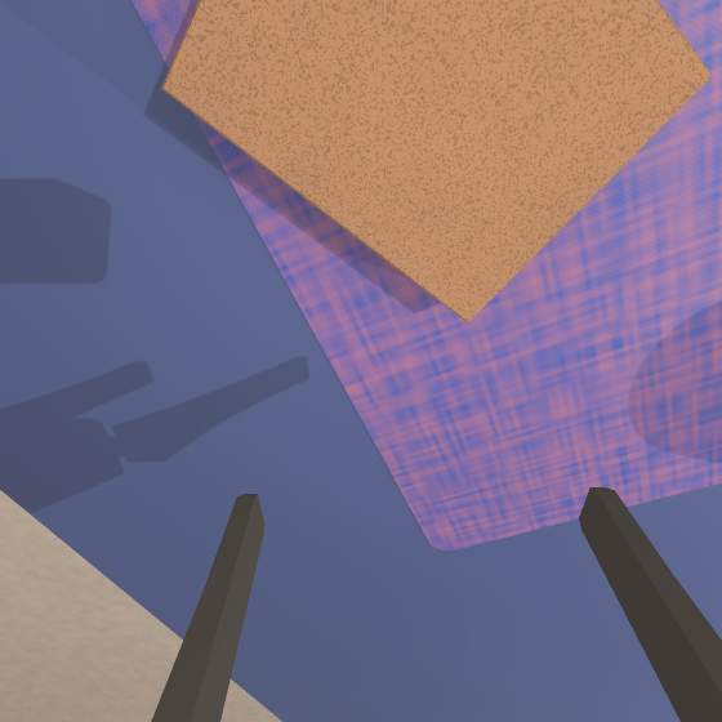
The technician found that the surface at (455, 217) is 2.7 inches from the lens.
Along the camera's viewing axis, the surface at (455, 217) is 2.7 inches out.
